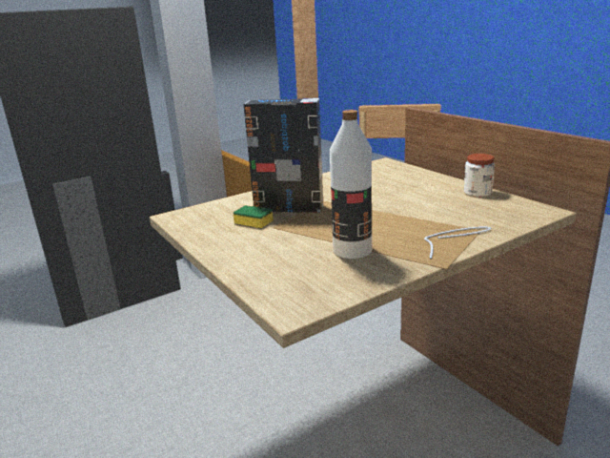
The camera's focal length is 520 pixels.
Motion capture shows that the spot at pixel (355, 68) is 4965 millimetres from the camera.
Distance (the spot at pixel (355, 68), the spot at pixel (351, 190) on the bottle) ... 4175 millimetres
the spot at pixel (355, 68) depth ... 4965 millimetres
